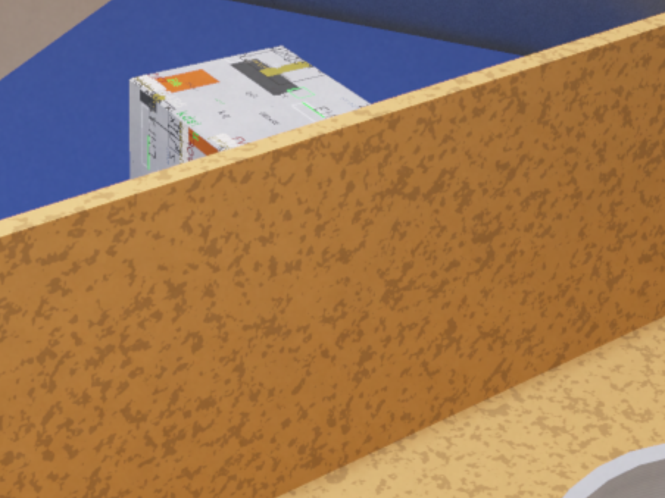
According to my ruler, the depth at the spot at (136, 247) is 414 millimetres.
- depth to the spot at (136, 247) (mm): 414
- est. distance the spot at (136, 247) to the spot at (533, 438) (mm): 169
